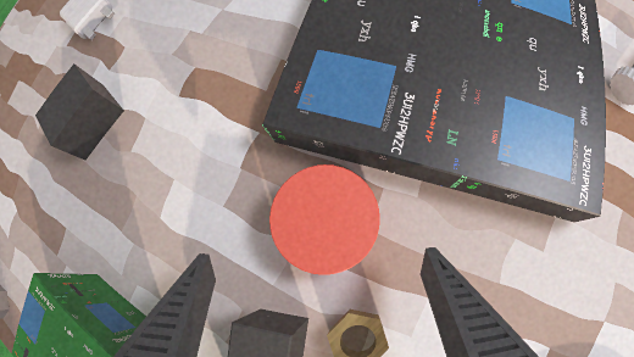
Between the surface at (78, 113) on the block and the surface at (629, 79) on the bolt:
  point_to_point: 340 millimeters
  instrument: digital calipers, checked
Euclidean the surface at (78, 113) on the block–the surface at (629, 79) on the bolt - 340 millimeters
